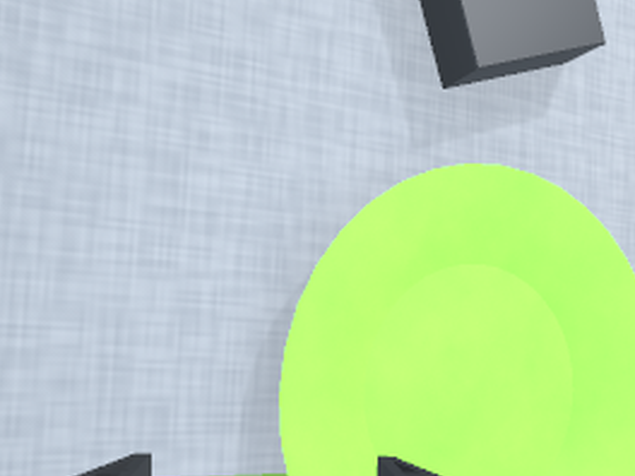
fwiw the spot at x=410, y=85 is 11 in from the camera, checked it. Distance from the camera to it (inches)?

11 in

